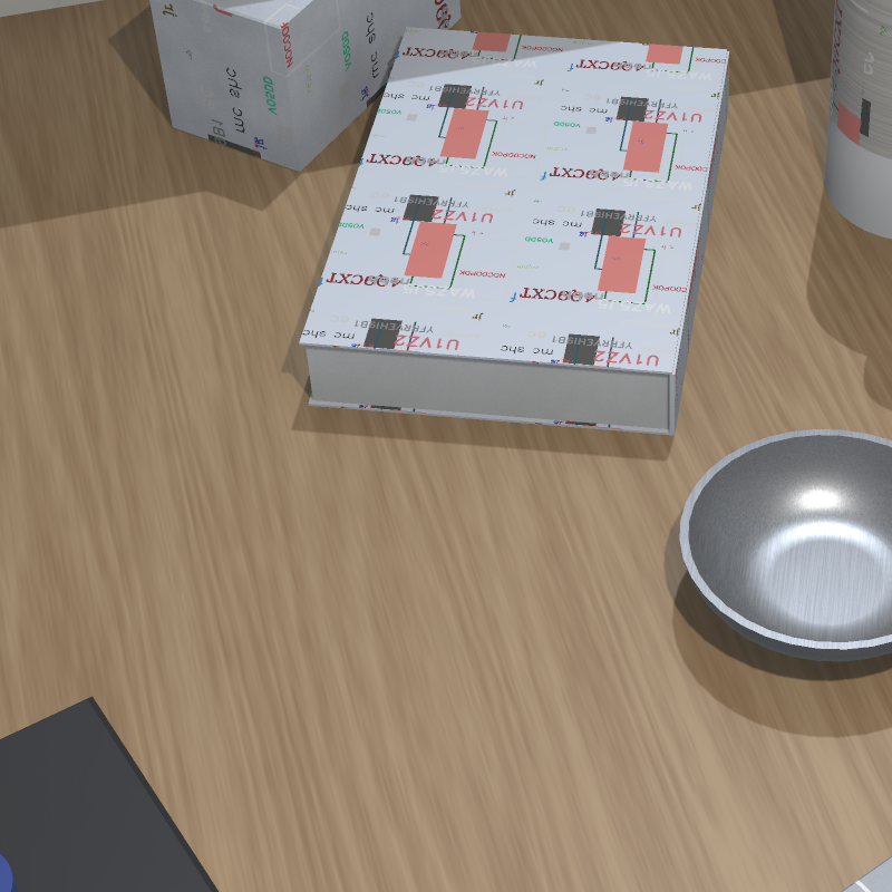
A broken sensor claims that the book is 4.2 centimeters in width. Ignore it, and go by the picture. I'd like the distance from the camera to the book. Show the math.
Real span ≈ 14.1 cm
Edge pixels: (343, 213), (705, 242)
Apparent span = sqrt((705 - 343)^2 + (242 - 213)^2) = 363 px
Focal length ≈ 2380 px
Distance from the camera = focal length * real span / apparent span = 2380 * 14.1 / 363 = 92.4 cm
